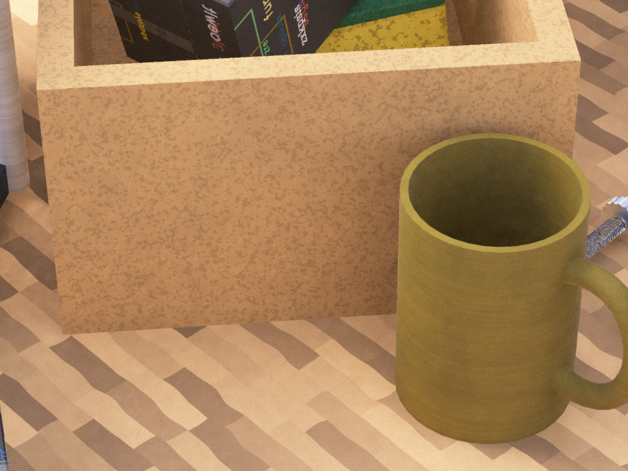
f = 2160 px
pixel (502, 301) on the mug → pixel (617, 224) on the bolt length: 14.1 centimeters.
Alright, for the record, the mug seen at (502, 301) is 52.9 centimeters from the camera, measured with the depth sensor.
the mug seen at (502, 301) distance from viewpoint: 52.9 centimeters.
